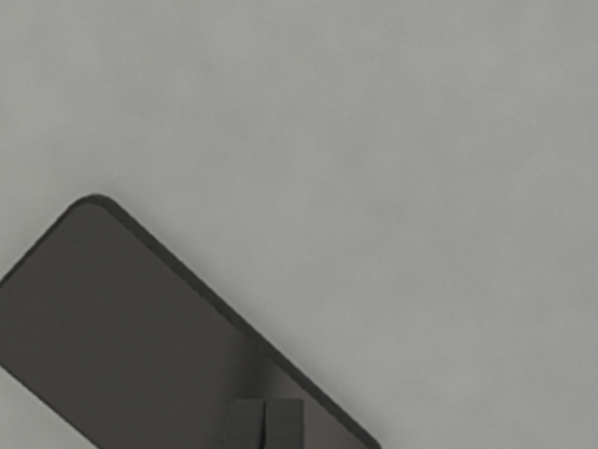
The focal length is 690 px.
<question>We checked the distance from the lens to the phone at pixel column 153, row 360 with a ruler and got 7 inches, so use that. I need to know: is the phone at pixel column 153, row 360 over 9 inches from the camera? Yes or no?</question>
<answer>No</answer>
